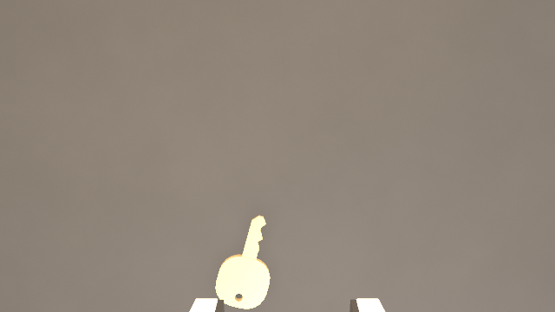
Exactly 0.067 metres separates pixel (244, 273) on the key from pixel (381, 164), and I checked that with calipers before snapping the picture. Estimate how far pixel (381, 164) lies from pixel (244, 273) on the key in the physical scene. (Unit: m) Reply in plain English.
From what you told me, 0.067 metres.
